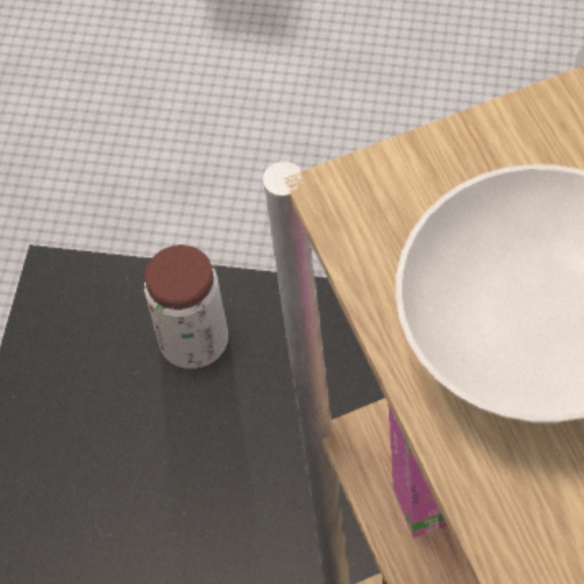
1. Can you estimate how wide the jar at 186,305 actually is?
~59 millimetres.
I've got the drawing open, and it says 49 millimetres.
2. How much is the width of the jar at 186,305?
49 millimetres.
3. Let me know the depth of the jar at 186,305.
~1322 millimetres.
